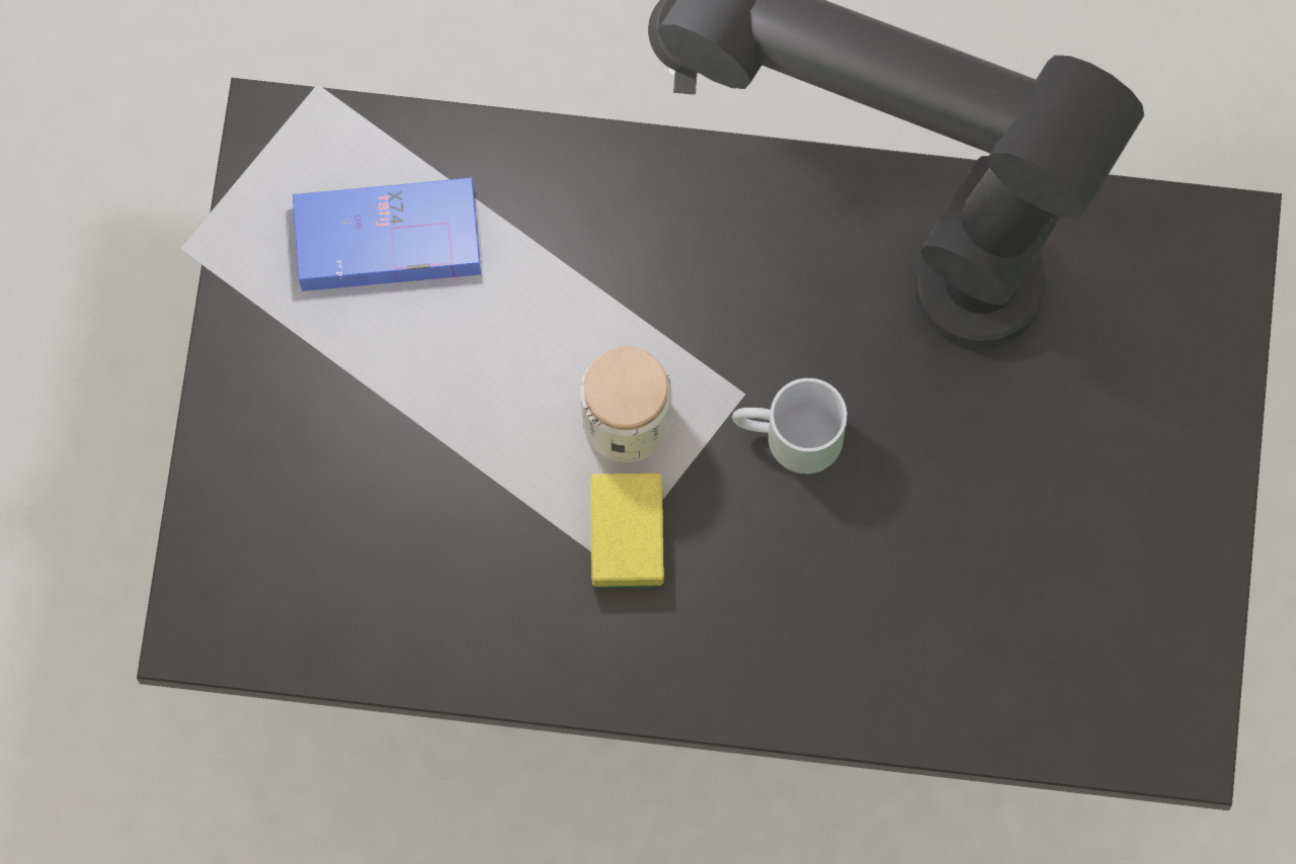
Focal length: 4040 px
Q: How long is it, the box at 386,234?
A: About 18cm
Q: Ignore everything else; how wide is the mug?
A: About 9cm
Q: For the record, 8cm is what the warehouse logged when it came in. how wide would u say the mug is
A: 8cm
